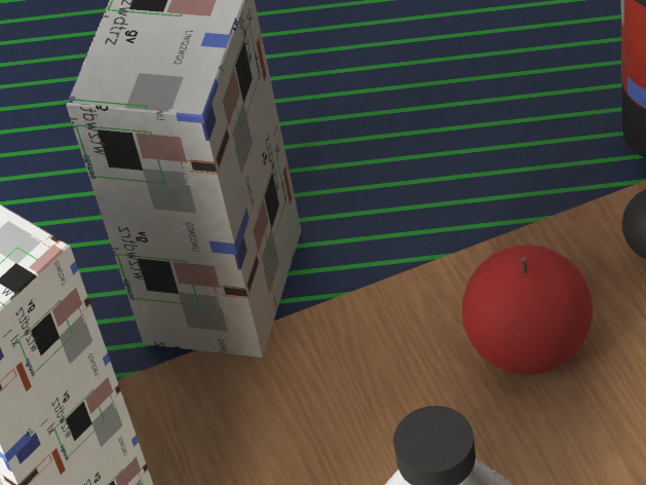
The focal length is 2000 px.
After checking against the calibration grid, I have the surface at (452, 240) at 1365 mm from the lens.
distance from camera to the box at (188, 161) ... 1175 mm
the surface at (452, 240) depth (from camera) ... 1365 mm
